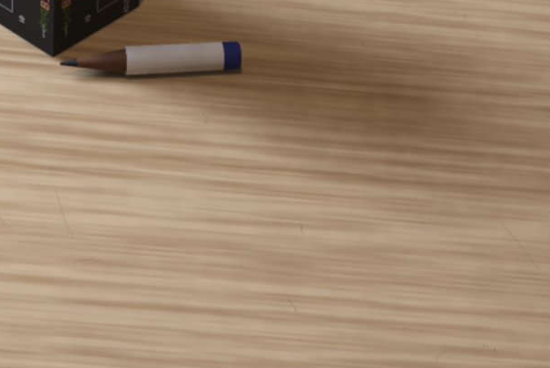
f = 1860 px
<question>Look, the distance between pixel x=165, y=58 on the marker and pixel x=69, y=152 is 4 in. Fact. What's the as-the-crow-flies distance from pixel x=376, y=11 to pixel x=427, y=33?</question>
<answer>I get 1.6 in.</answer>
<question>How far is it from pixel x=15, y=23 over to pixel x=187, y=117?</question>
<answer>5.5 in</answer>
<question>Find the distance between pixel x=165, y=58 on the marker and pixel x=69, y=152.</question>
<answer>4 in</answer>
